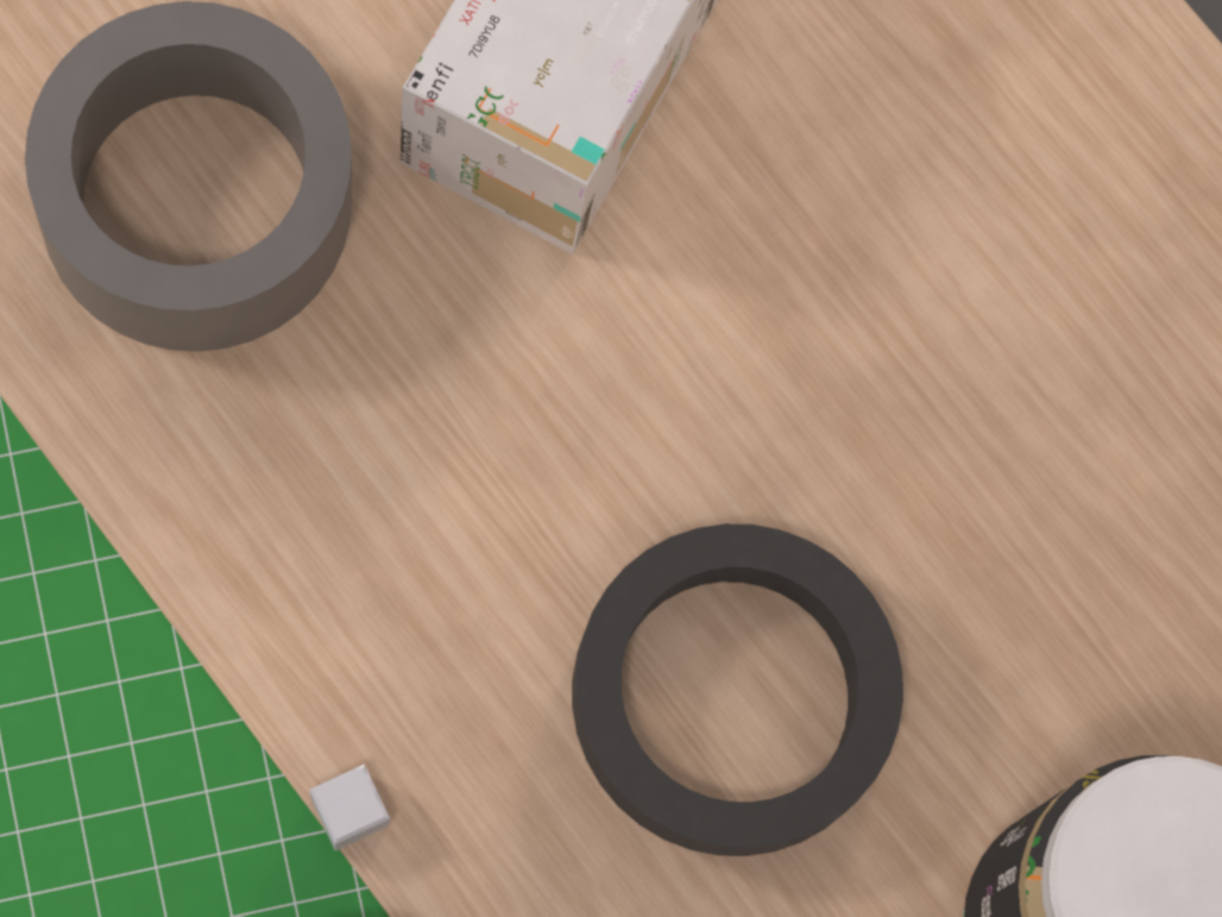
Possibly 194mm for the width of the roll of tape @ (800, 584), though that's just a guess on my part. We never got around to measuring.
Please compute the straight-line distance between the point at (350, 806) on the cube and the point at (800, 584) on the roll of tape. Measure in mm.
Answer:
161mm.
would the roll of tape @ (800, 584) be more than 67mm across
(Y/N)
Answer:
Y.
